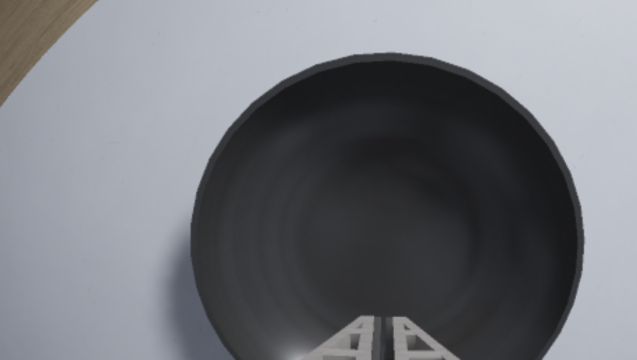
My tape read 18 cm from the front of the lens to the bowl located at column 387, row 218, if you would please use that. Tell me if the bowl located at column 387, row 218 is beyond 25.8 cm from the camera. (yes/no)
no
